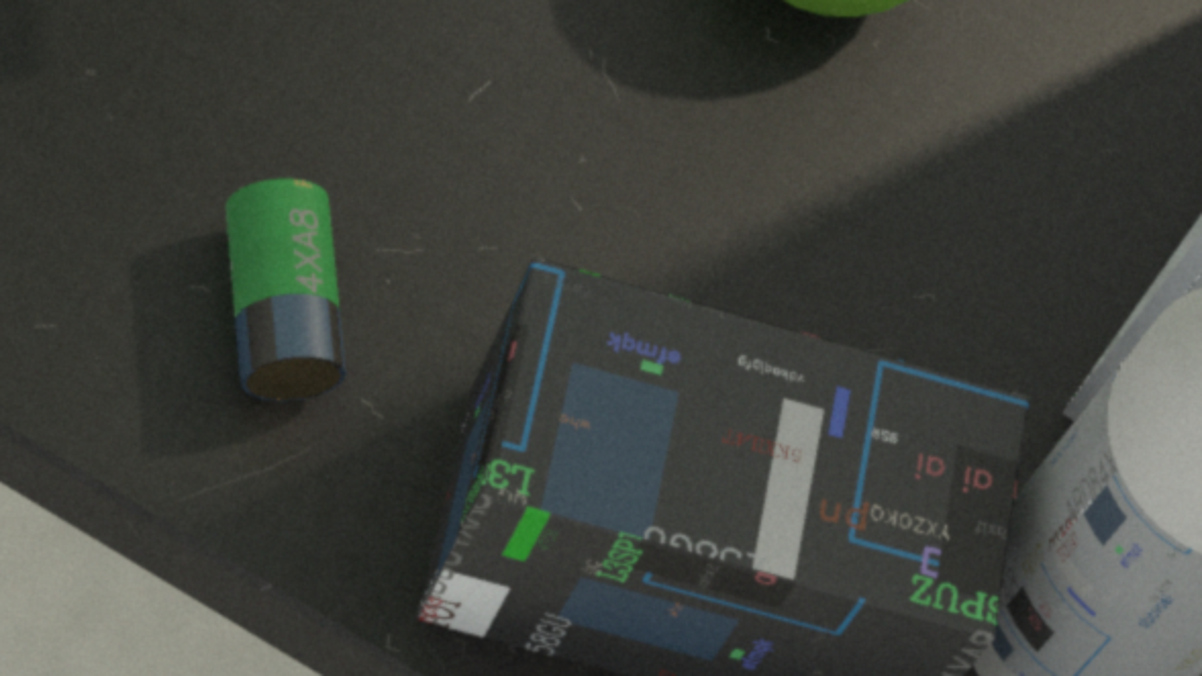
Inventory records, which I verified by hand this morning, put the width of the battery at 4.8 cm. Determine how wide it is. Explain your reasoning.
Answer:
Physical size ~ 4.8 cm, as given
There's nothing to calculate: the width is 4.8 cm.
